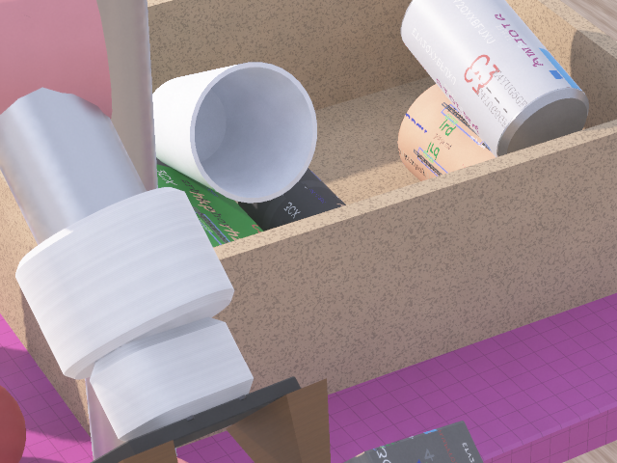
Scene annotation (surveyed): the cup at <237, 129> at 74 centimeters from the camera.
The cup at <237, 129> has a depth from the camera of 74 centimeters.
